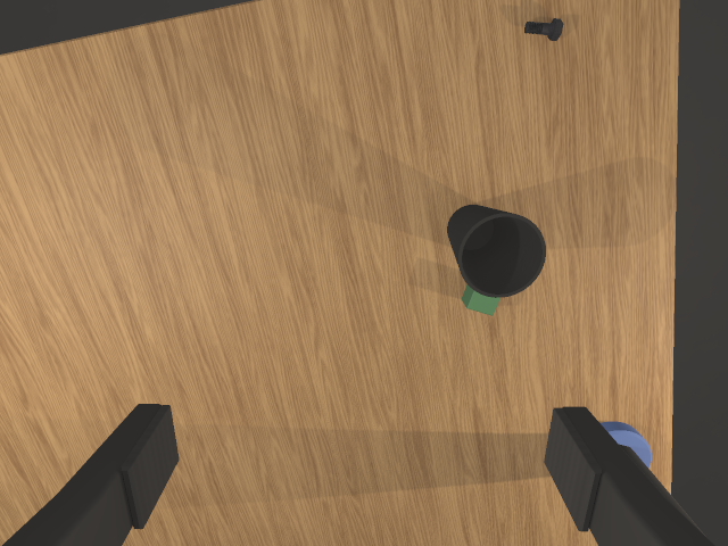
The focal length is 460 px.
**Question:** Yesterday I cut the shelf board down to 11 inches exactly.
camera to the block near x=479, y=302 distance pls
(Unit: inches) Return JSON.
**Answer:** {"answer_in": 18.5}

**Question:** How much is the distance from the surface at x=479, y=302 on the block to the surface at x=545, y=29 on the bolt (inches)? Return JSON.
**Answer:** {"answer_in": 10.1}

